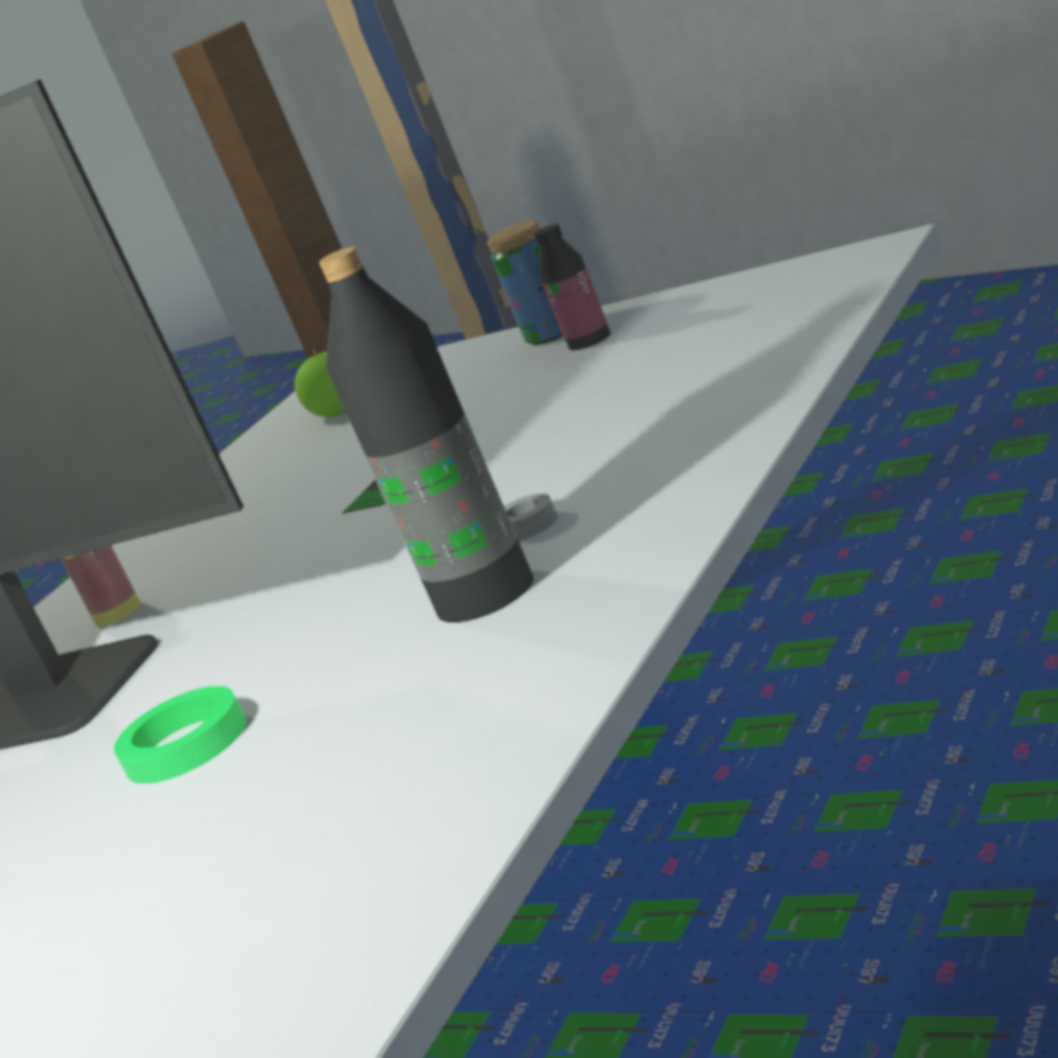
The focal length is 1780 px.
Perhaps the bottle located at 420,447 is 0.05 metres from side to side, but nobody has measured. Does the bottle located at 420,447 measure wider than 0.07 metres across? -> yes
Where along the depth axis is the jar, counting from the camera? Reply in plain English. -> The distance between the lens and the jar is 2.1 metres.
